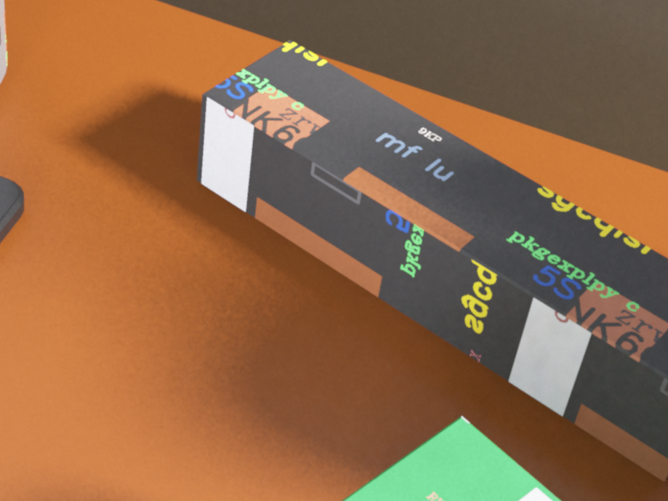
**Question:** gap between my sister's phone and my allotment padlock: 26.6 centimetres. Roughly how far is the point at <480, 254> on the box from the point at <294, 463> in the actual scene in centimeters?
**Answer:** 8.6

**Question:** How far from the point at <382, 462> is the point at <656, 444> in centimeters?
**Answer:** 8.4

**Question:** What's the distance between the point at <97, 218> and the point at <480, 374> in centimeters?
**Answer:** 14.3

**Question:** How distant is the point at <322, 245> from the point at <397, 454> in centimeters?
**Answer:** 8.6

